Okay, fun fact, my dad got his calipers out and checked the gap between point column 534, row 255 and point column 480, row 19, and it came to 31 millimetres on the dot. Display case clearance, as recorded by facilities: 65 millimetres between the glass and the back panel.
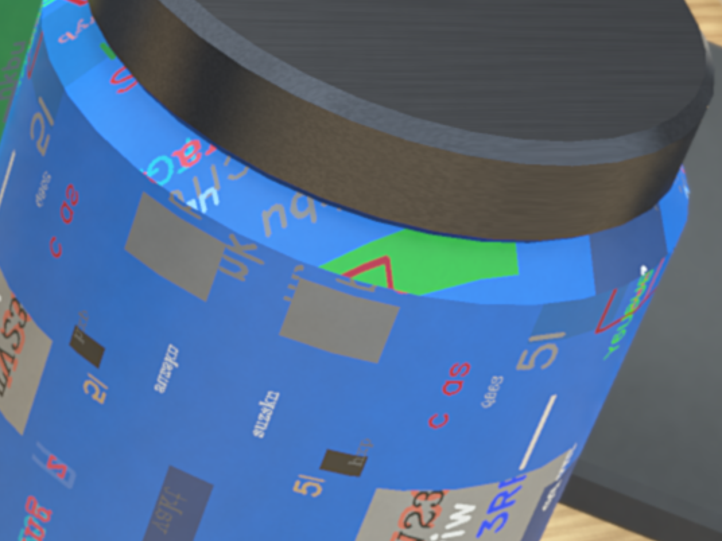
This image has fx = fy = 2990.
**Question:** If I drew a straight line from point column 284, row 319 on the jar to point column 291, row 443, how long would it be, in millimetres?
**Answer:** 18 millimetres

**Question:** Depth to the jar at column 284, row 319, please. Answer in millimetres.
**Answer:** 352 millimetres

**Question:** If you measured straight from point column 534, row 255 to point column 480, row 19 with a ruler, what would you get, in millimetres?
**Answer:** 31 millimetres

